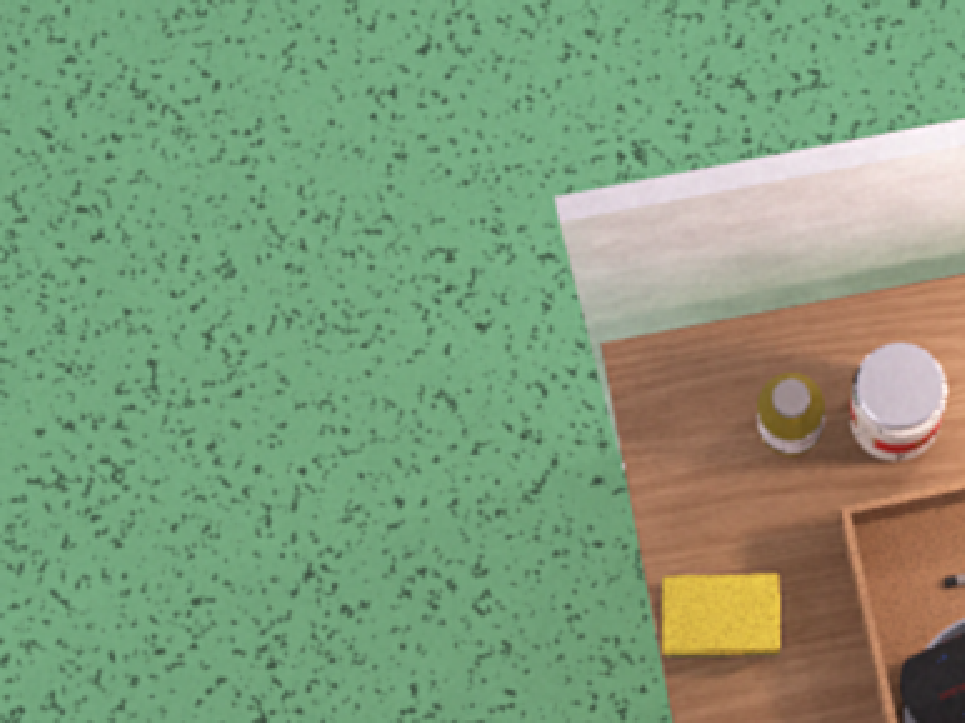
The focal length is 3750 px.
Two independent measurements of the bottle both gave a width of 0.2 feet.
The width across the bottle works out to 0.2 feet.
